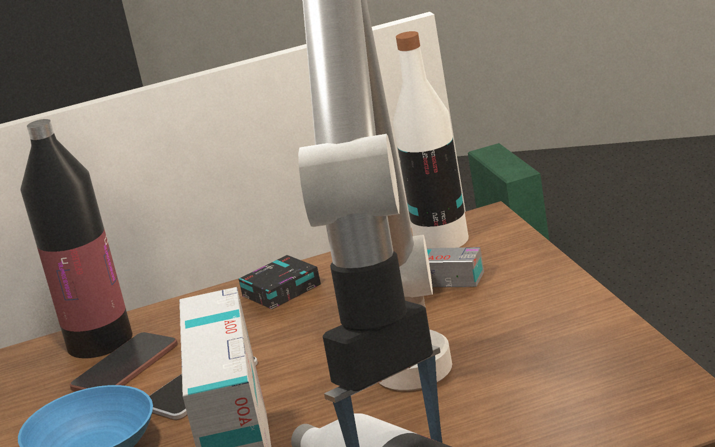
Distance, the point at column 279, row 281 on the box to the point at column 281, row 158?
Estimated: 1.1 ft.
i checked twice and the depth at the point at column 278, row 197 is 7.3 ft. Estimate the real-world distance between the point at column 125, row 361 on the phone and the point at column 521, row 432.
It comes to 1.8 ft.
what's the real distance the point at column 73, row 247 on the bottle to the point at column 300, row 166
It comes to 2.2 ft.
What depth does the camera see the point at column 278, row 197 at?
7.3 ft.
